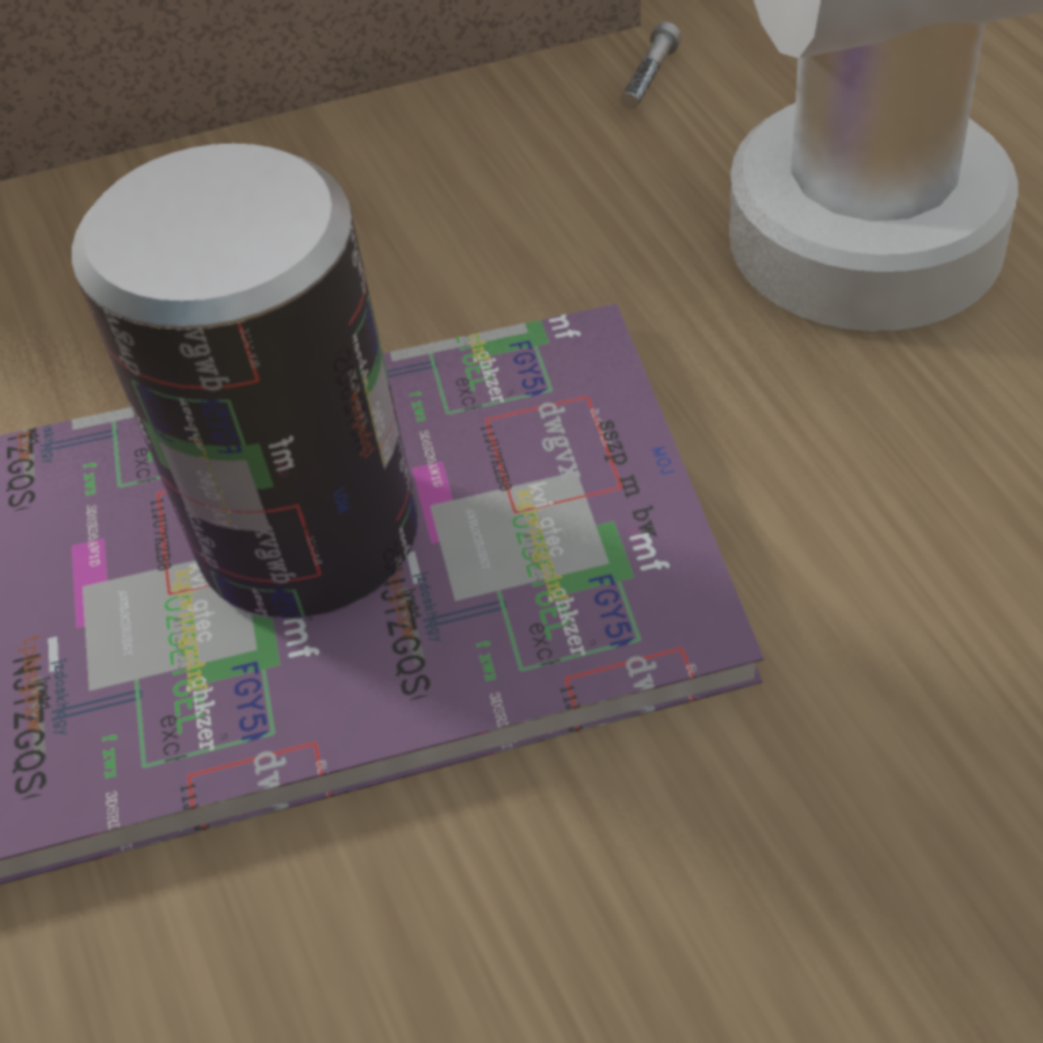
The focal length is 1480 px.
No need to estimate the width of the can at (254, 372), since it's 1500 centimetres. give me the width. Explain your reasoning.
1500 centimetres can't be right, so I'll go by the picture.
Distance: about 37.3 cm
Opposite edges: (140, 430), (376, 330)
Apparent size = sqrt((376 - 140)^2 + (430 - 330)^2) = 256 px
Physical size = distance * apparent size / focal length = 37.3 * 256 / 1480 = 6.5 cm
